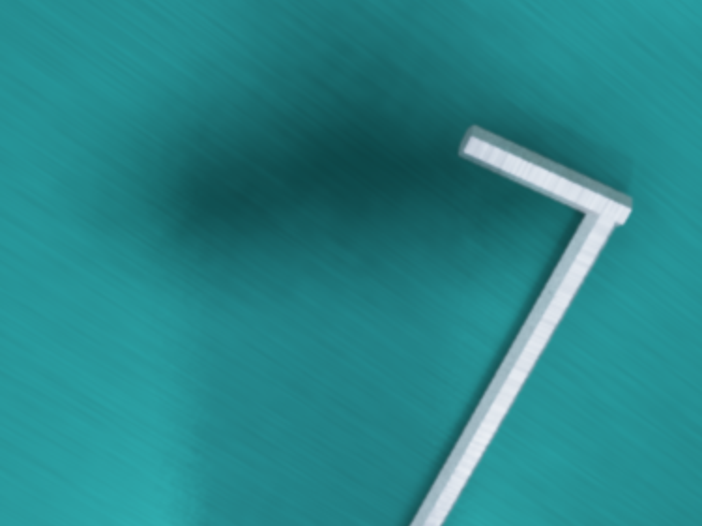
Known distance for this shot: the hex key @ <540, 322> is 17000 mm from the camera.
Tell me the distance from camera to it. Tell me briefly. It looks closer to 193 mm, so I'd double-check that 17000 mm.
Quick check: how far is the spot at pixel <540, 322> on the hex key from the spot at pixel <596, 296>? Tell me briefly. Just about 13 mm.
